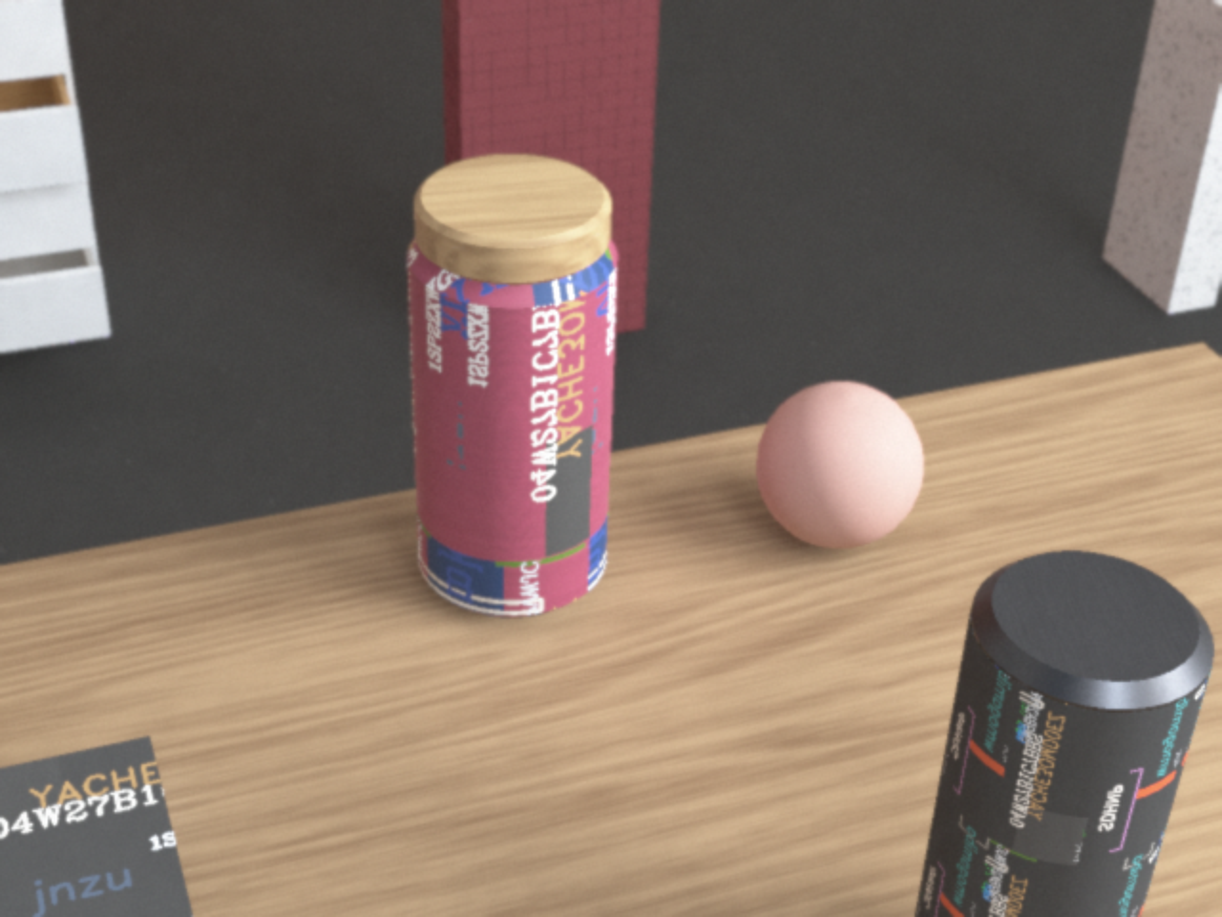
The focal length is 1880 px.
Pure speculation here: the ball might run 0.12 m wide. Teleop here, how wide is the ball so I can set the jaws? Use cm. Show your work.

Distance ≈ 62.7 cm
Edge pixels: (757, 465), (923, 465)
Size in pixels = 923 − 757 = 166 px
Real size = distance × size in pixels / focal length = 62.7 × 166 / 1880 = 5.5 cm
